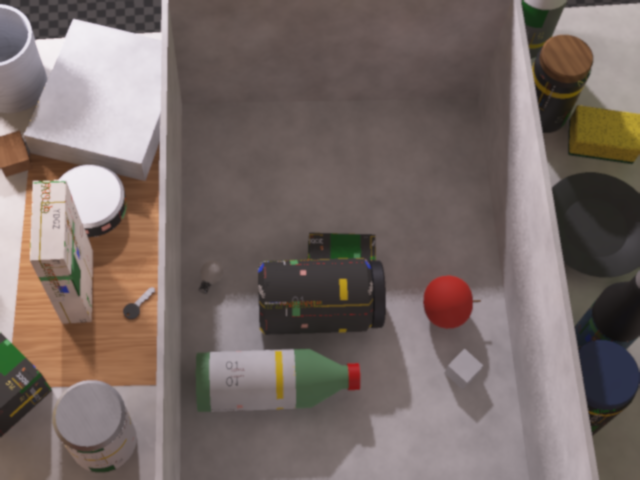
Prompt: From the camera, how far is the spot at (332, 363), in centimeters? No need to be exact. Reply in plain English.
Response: Relative to the camera, the spot at (332, 363) sits at a depth of 114 centimeters.

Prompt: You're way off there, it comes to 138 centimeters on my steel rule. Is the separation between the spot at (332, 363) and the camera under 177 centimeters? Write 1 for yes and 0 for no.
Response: 1

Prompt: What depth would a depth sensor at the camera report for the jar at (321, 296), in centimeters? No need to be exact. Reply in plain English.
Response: The range from the camera to the jar at (321, 296) is 138 centimeters.

